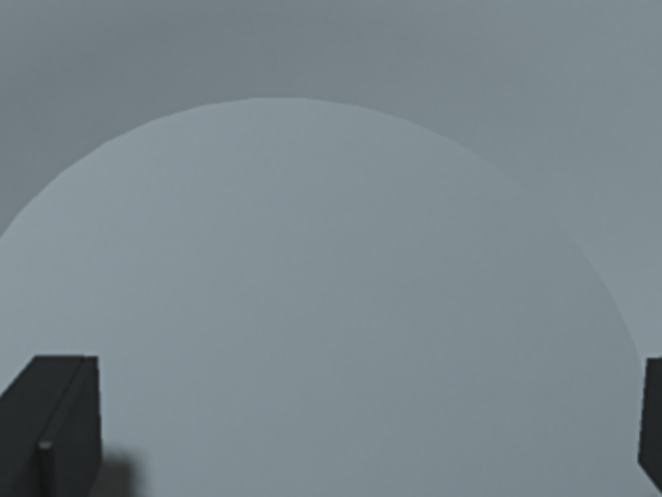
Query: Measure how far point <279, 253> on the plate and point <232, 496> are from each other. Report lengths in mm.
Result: Going straight from point <279, 253> on the plate to point <232, 496> covers 43 mm.
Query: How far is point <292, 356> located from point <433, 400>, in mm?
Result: Going straight from point <292, 356> to point <433, 400> covers 25 mm.
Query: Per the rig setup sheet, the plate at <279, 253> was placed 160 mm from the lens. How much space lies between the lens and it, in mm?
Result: The plate at <279, 253> sits 160 mm from the camera.
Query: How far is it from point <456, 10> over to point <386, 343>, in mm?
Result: Going straight from point <456, 10> to point <386, 343> covers 70 mm.
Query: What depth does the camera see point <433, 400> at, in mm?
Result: Seen from the camera, point <433, 400> lies at a depth of 152 mm.
